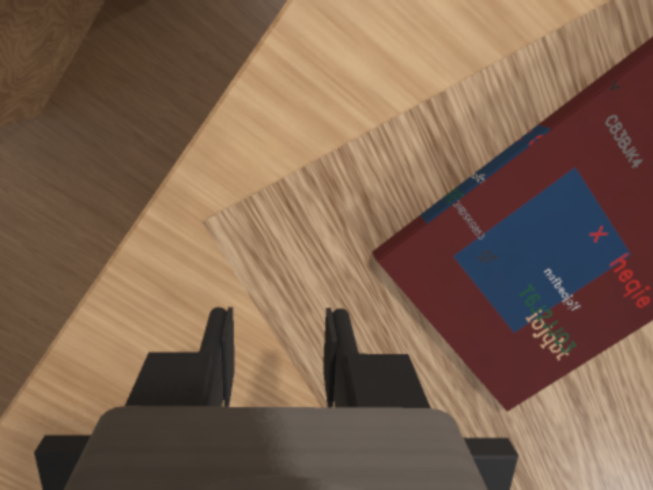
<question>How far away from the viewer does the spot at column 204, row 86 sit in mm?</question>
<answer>1047</answer>
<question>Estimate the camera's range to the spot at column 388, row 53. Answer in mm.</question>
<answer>216</answer>
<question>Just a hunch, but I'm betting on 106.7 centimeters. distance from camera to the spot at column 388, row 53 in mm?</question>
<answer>216</answer>
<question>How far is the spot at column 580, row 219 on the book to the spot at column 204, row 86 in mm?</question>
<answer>954</answer>
